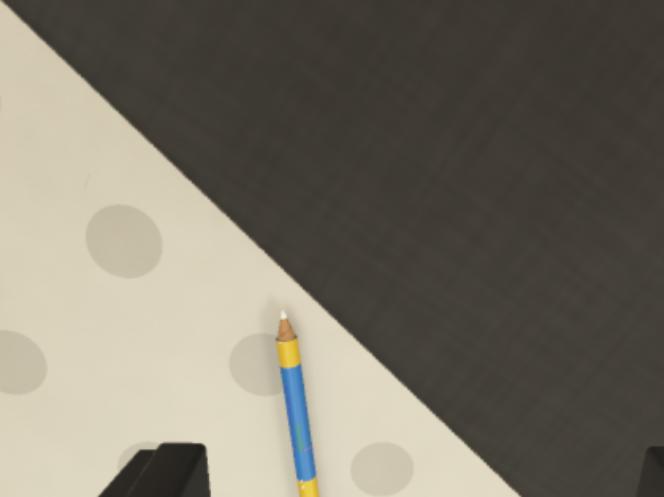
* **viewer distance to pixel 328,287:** 6.9 inches.
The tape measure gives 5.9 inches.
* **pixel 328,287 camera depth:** 5.9 inches.
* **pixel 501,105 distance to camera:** 5.4 inches.
